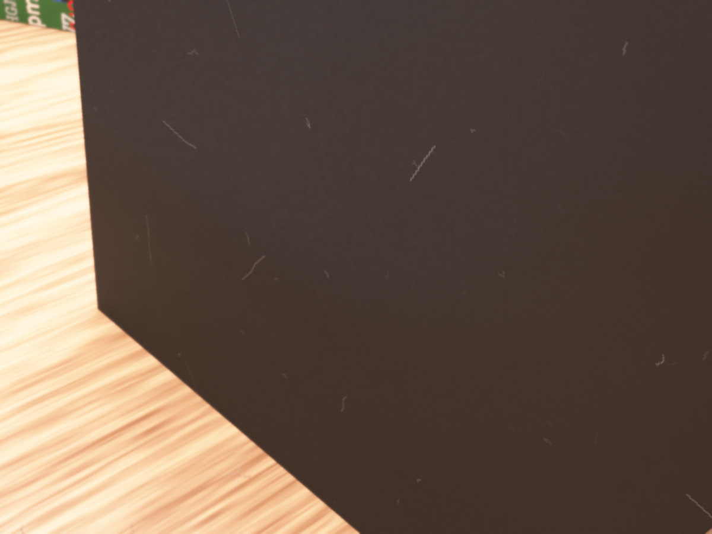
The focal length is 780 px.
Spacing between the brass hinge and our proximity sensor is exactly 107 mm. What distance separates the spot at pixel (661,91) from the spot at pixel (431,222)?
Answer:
Around 58 mm
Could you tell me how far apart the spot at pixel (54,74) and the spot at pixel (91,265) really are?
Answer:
Around 134 mm
